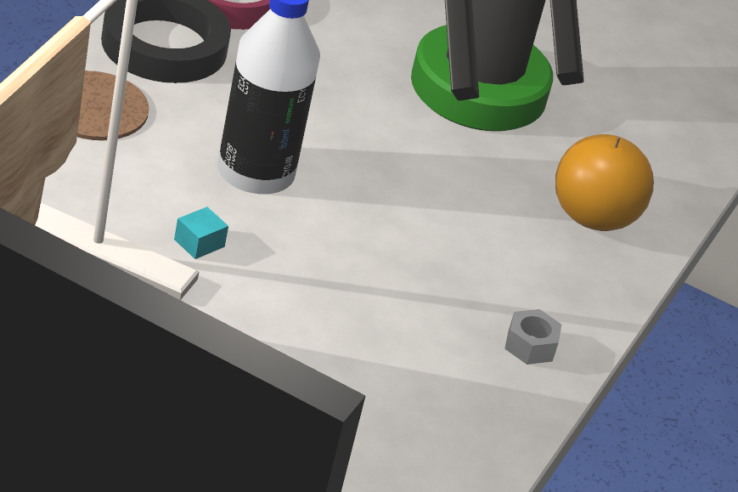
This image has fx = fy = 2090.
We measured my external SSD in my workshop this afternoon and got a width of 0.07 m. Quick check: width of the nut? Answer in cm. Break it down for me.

Distance: about 161.2 cm
Endpoints: (508, 329), (557, 344)
Apparent size = sqrt((557 - 508)^2 + (344 - 329)^2) = 51 px
Actual size = distance * apparent size / focal length = 161.2 * 51 / 2090 = 3.9 cm
